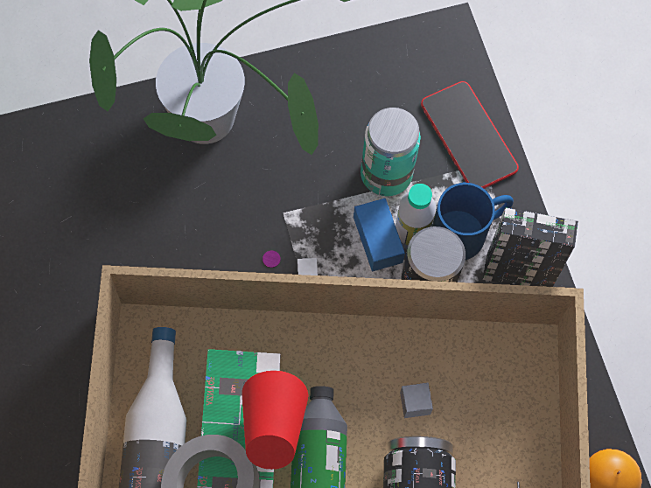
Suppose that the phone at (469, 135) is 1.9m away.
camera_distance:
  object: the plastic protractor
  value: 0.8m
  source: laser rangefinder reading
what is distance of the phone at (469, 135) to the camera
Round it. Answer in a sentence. No need to estimate: it's 1.9m.
